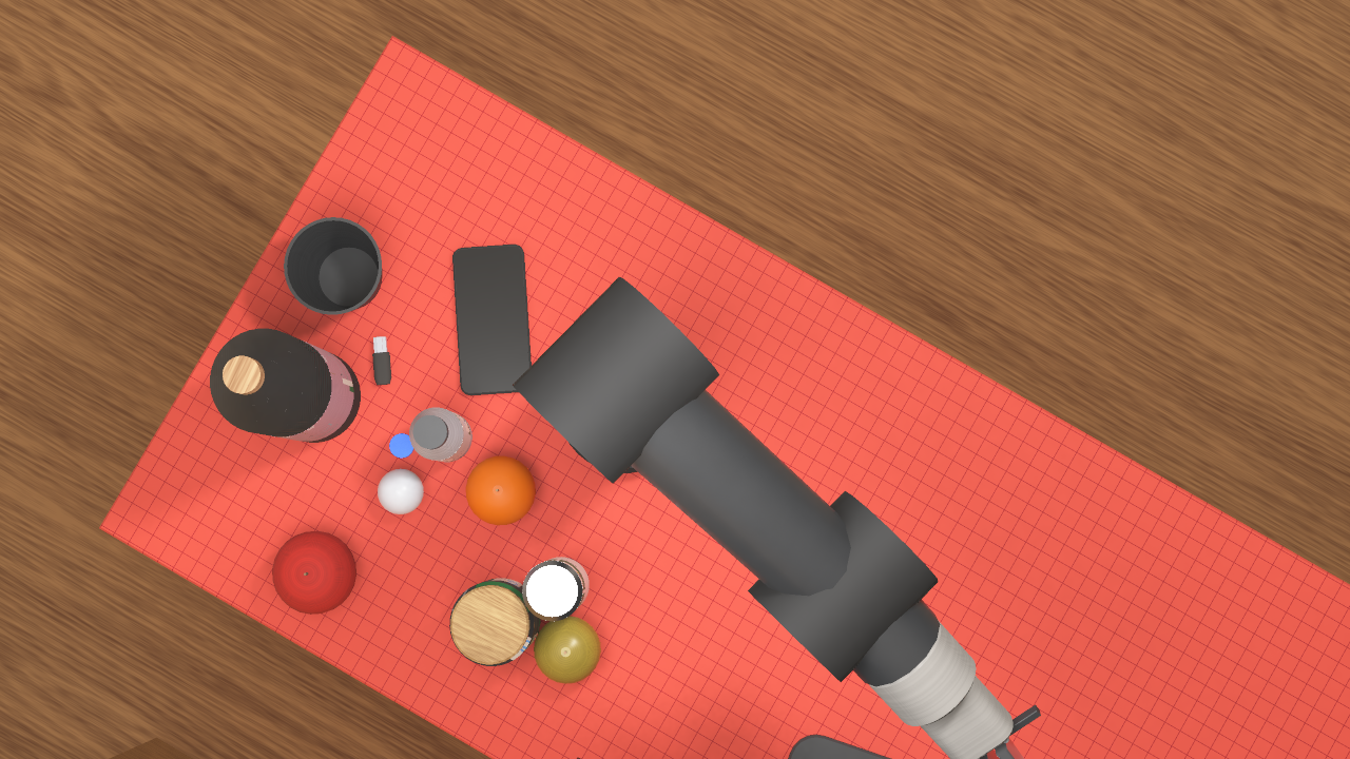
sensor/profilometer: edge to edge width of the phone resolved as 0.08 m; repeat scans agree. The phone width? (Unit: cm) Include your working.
True size ≈ 8.0 cm (given)
Answer: 8.0 cm
